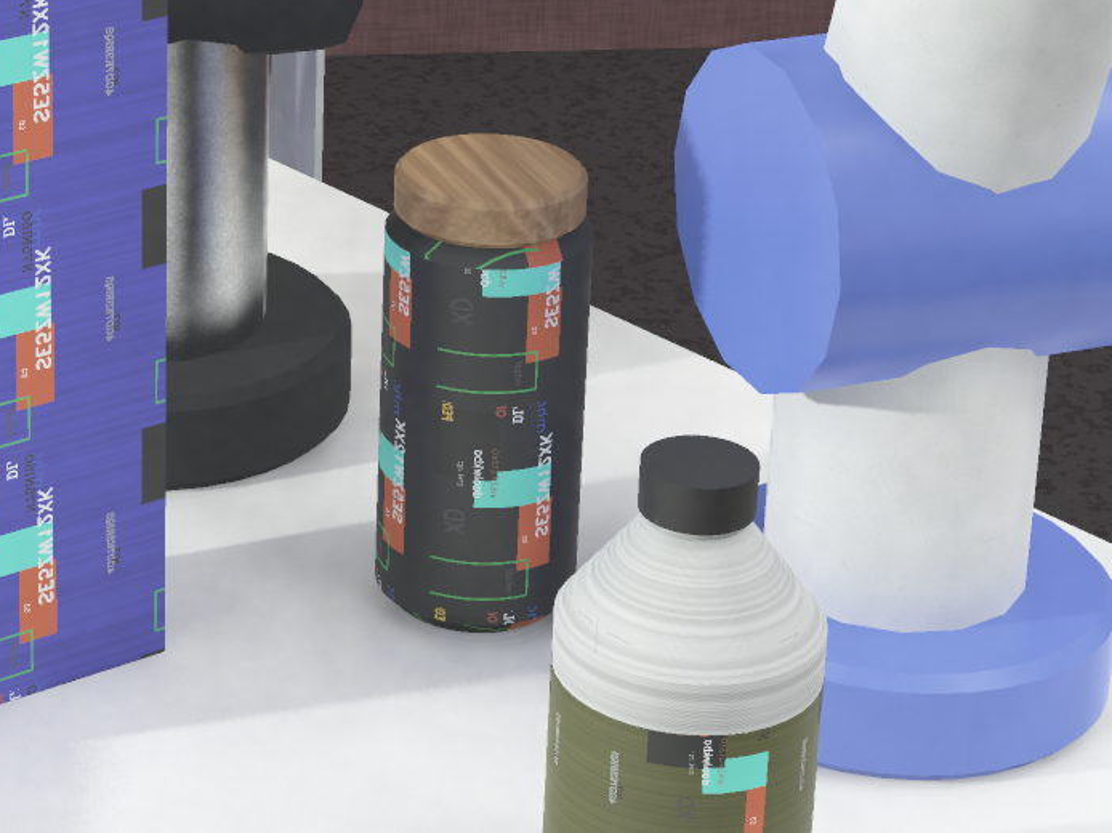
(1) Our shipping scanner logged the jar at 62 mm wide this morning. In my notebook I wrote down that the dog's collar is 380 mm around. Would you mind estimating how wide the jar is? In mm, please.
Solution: 62 mm
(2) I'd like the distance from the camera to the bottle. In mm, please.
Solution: roughly 899 mm
